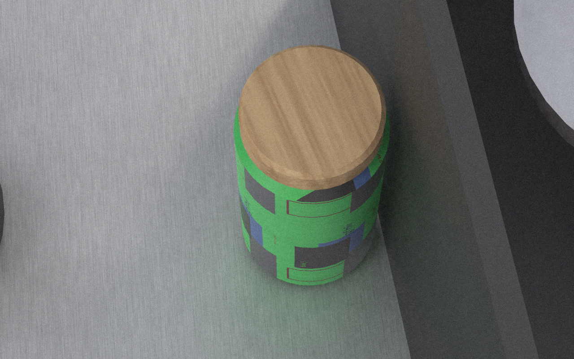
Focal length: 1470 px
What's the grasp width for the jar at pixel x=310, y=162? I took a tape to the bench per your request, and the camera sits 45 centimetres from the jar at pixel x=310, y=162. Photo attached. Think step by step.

Depth ≈ 45.0 cm (your figure)
Edge pixels: (236, 165), (384, 165)
Size in the image = 384 − 236 = 148 px
Actual size = depth × size in the image ÷ focal length = 45.0 × 148 ÷ 1470 = 4.5 cm
